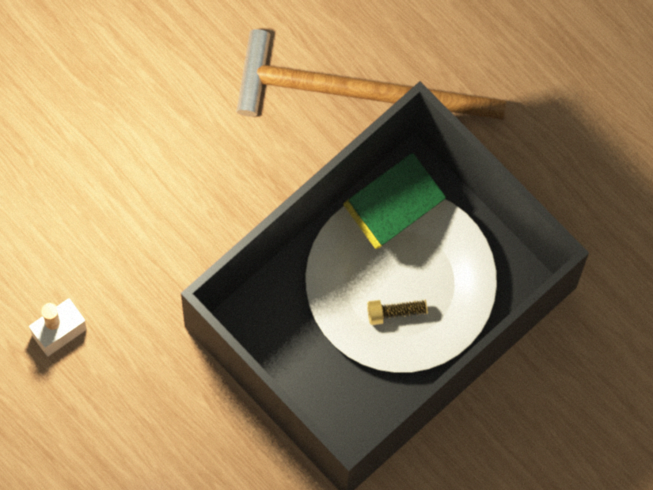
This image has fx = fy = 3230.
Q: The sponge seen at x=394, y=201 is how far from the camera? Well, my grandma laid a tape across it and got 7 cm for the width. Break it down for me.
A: True size = 7.0 cm (from the question)
Endpoints: (377, 178), (411, 223)
Apparent size = √((411 − 377)² + (223 − 178)²) = 56 px
Depth = focal length × true size / apparent size = 3230 × 7.0 / 56 = 403.8 cm
